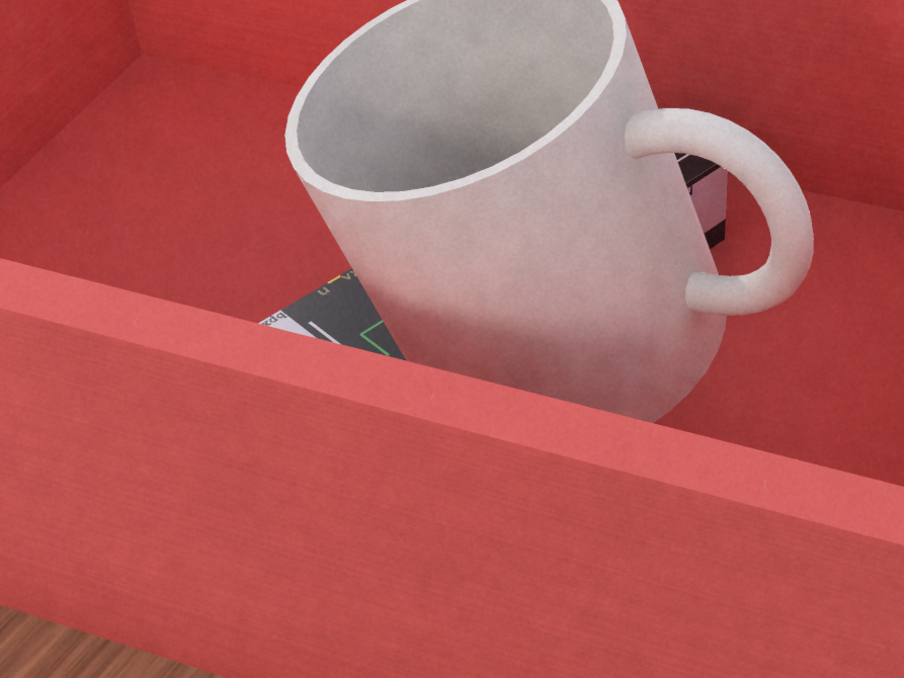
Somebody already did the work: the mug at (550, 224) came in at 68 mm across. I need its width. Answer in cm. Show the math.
Real size ≈ 6.8 cm (your figure)
There's nothing to calculate: the width is 6.8 cm.
